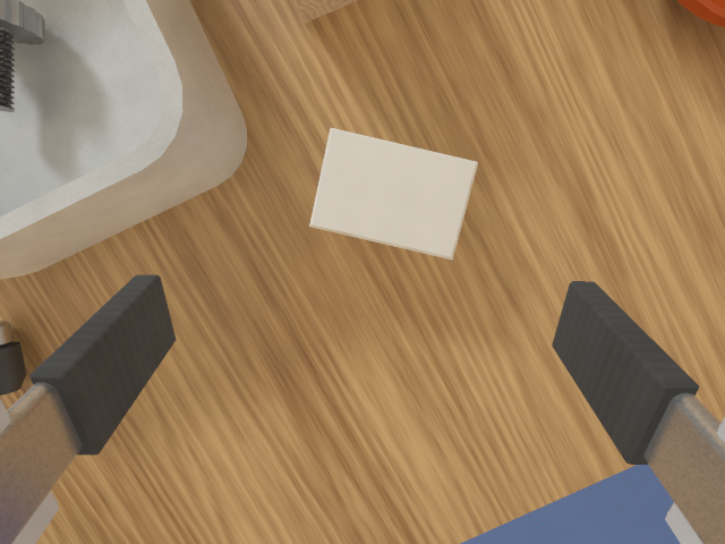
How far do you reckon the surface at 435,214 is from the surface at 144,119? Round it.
Around 6 inches.
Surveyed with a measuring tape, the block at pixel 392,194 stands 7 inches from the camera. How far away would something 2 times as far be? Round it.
That would be 14 inches.
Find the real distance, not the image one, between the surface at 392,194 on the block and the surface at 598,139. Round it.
Straight line: 5 inches.
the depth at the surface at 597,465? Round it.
9 inches.
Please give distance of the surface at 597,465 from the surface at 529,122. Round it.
8 inches
